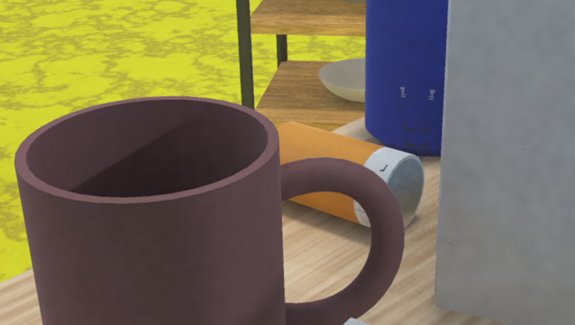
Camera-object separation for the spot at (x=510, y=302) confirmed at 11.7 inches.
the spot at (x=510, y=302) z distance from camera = 11.7 inches
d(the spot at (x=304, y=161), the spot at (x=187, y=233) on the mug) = 1.9 inches
